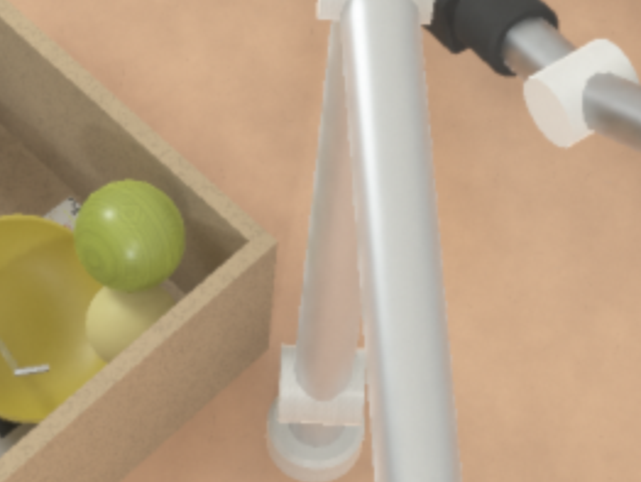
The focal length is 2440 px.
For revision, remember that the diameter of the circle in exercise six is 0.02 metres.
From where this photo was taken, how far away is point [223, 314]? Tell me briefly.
Roughly 1.68 metres.

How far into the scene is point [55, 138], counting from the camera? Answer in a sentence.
Point [55, 138] sits about 1.81 metres away.

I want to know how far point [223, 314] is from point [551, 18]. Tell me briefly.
Close to 0.31 metres.

